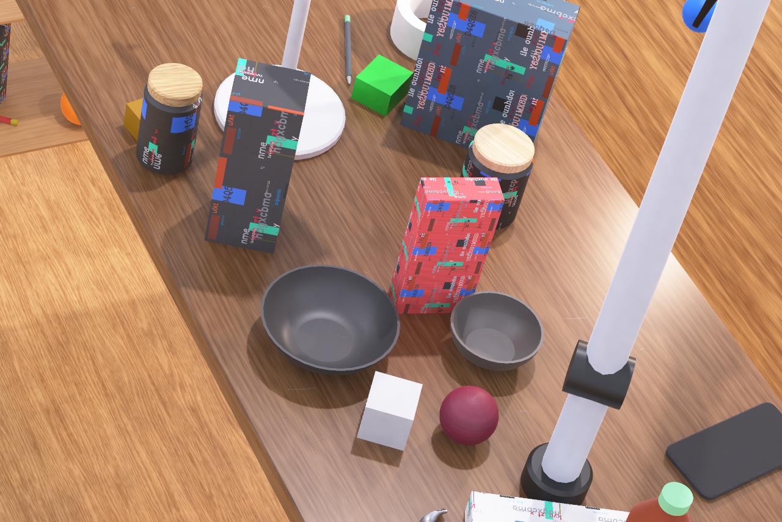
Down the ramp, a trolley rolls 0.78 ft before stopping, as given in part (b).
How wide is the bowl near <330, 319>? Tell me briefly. In reality, the bowl near <330, 319> is 0.5 ft wide.
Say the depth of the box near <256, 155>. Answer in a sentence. The camera sees the box near <256, 155> at a depth of 6.9 ft.
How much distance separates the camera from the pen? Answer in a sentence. The camera sees the pen at a depth of 8.1 ft.
